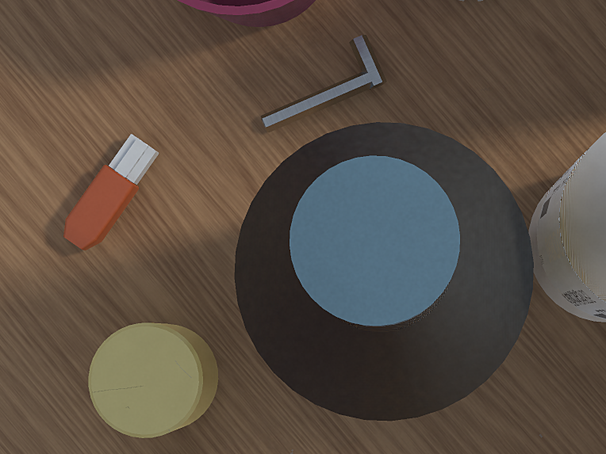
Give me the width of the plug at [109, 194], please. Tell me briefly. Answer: Something like 1.5 cm.
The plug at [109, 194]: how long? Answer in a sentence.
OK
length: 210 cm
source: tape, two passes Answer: I think there's been a mix-up: it looks like 4.6 cm, not 210 cm.
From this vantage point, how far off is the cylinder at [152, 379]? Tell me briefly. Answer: Around 51.1 cm.
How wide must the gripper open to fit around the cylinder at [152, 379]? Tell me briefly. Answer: Just about 4.9 cm.
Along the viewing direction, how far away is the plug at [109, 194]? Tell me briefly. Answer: Close to 55 cm.
